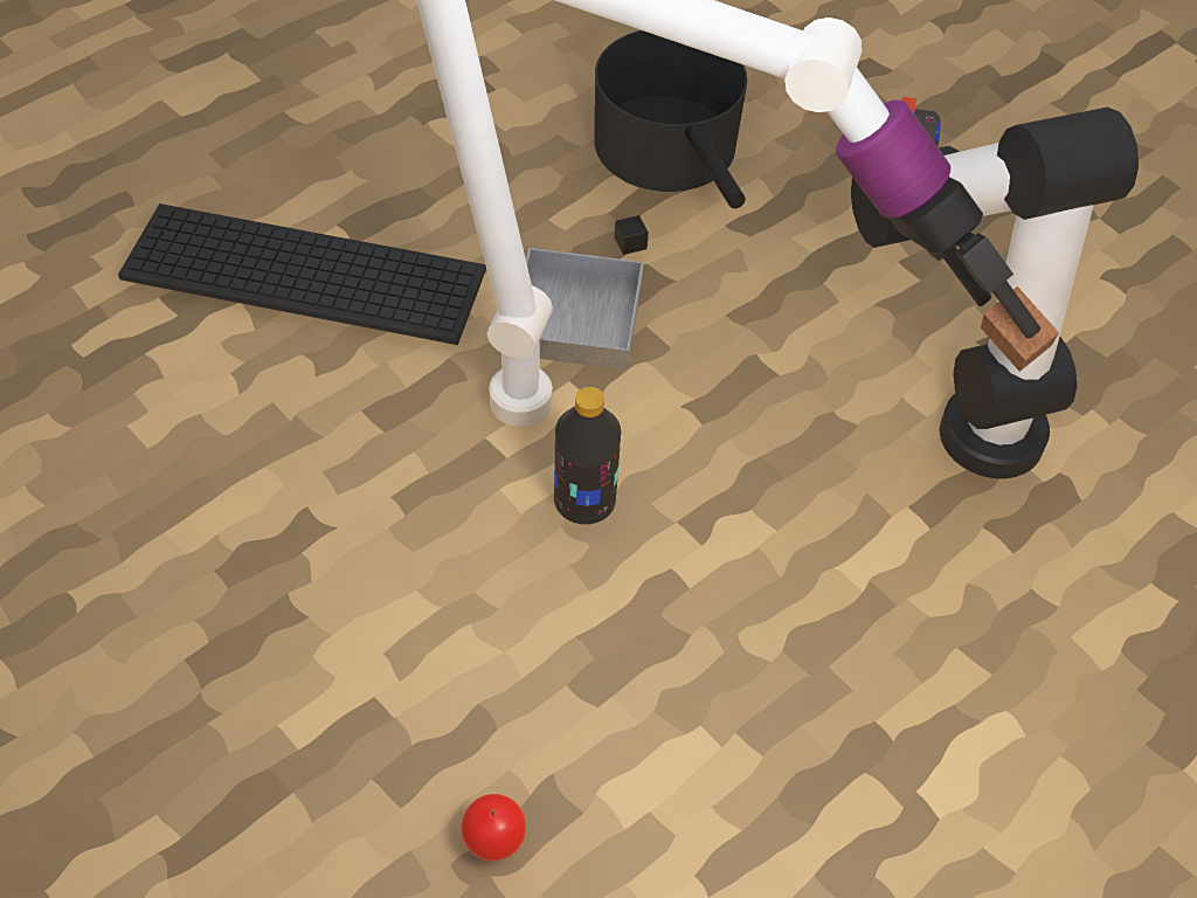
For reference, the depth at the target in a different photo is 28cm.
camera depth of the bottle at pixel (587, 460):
157cm
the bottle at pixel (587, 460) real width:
7cm
